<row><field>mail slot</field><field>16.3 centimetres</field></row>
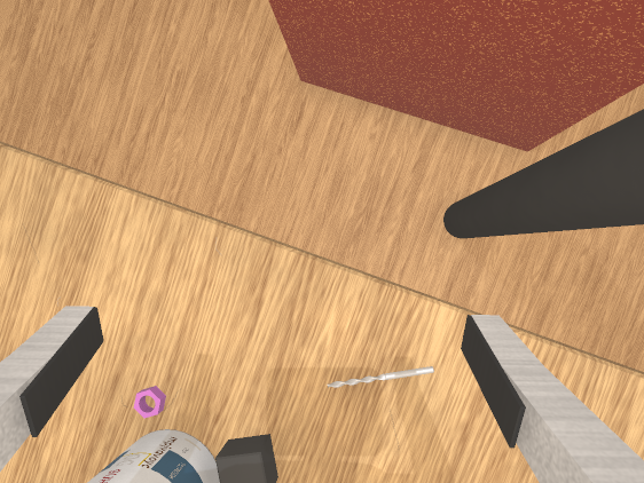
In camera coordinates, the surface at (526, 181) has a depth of 54.9 centimetres.
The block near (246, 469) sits 25.4 centimetres from the camera.
